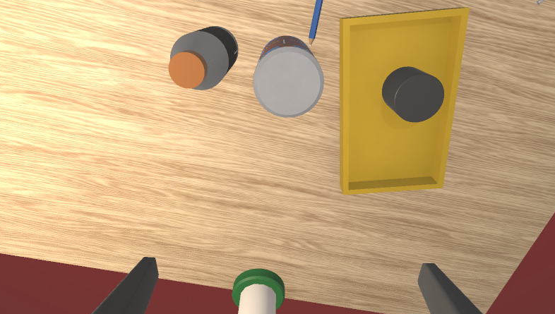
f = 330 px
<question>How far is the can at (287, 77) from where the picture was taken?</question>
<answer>approximately 11.6 inches</answer>
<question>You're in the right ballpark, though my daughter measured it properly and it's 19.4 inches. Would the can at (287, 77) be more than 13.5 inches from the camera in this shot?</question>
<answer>yes</answer>
